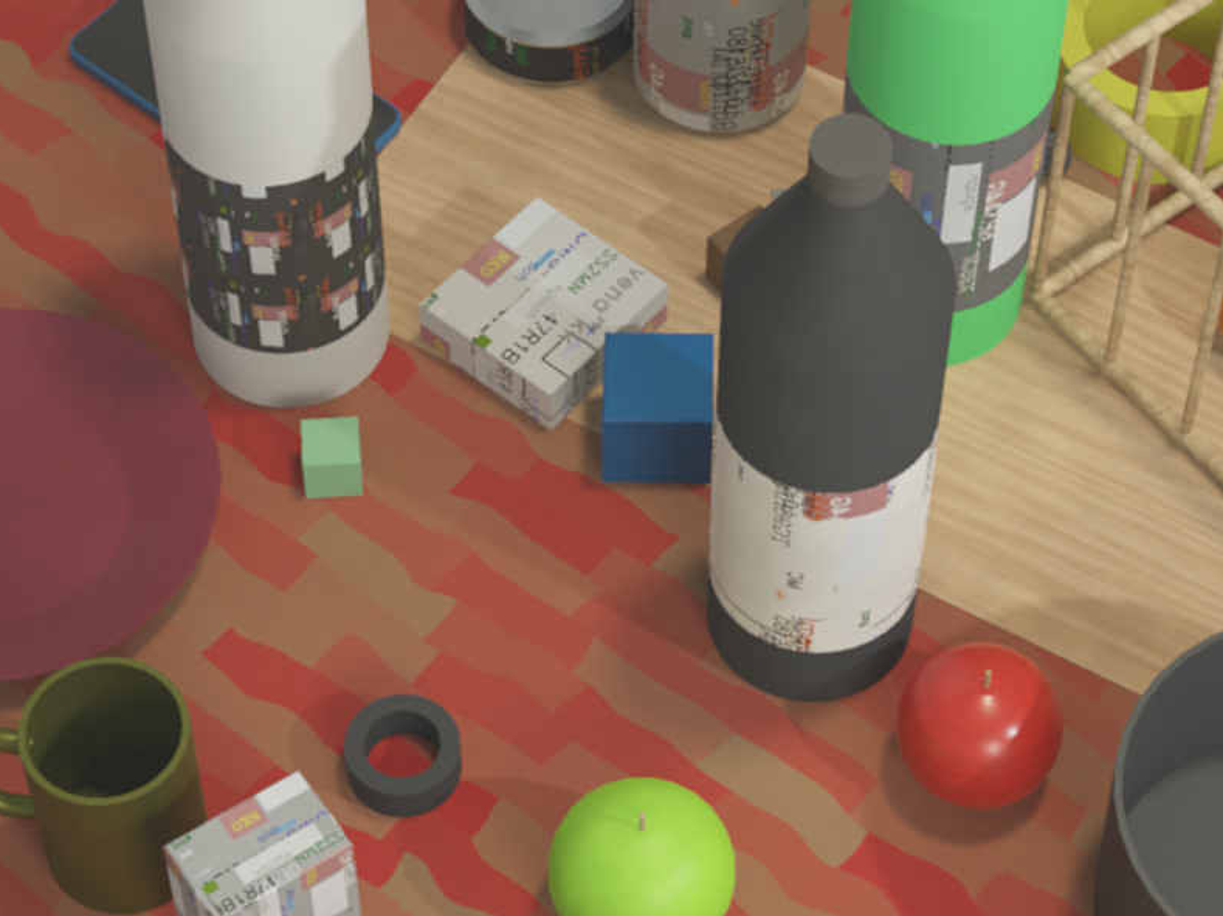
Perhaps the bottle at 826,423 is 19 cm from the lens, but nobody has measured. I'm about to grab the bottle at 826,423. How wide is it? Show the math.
Distance from the camera ≈ 142.3 cm
Edges: (717, 402), (940, 413)
Size in pixels = √((940 − 717)² + (413 − 402)²) = 223 px
Focal length ≈ 3710 px
True size = distance from the camera × size in pixels ÷ focal length = 142.3 × 223 ÷ 3710 = 8.6 cm
